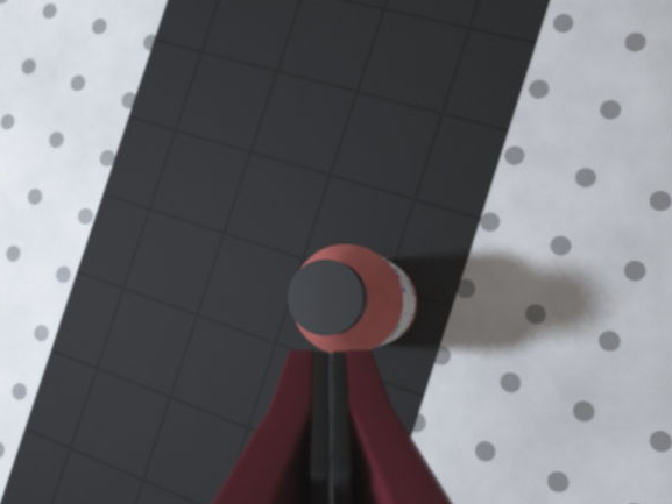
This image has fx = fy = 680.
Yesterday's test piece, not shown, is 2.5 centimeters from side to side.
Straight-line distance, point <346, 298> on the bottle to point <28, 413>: 28.7 centimeters.
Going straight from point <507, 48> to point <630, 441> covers 23.3 centimeters.
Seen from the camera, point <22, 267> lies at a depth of 45.2 centimeters.
